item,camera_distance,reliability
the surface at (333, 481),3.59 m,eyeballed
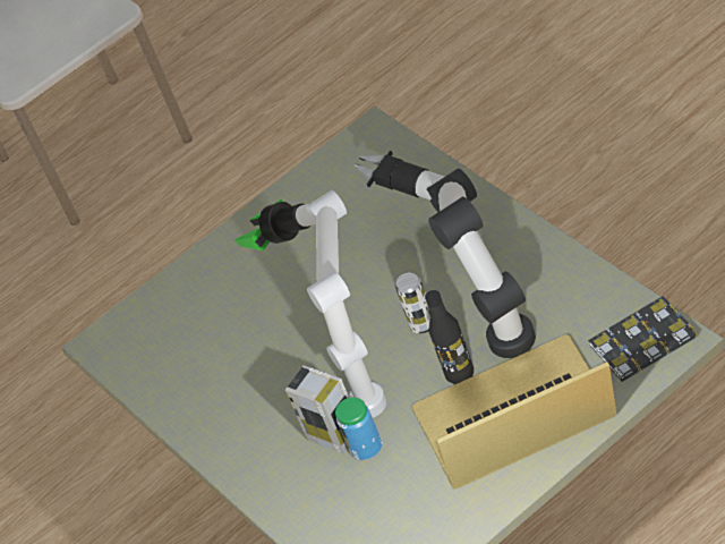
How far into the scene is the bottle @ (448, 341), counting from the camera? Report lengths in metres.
4.35 metres
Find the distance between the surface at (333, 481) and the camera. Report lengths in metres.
4.36 metres
